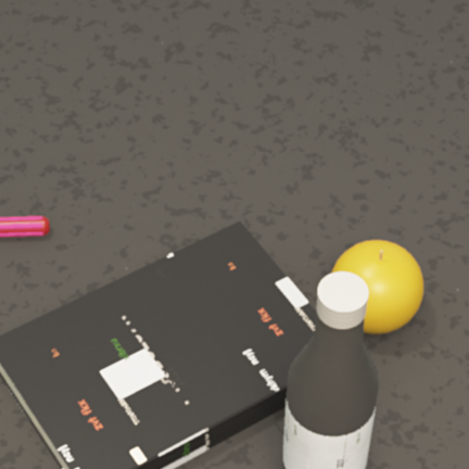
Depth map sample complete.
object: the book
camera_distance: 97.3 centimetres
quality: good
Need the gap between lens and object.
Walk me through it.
Distance = 97.3 cm, as given
No estimate is needed, so the answer is 97.3 cm.
